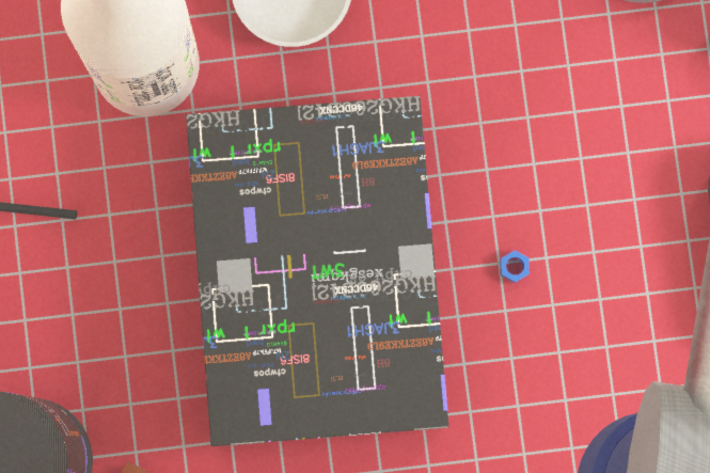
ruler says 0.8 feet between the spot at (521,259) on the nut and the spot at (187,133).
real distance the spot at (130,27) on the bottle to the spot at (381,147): 0.7 feet
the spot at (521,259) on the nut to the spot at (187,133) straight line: 0.8 feet
